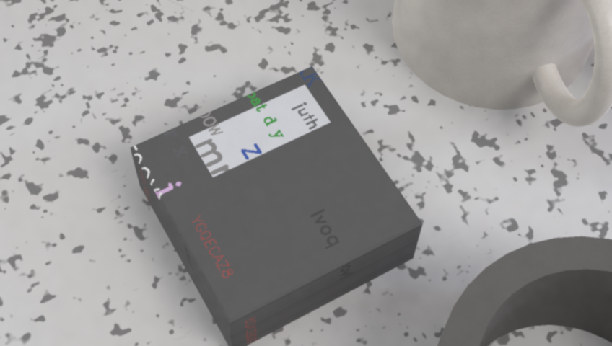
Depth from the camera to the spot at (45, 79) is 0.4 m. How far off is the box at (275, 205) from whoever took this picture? 0.339 m
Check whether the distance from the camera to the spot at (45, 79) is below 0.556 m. yes
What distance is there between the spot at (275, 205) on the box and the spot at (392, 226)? 0.041 m
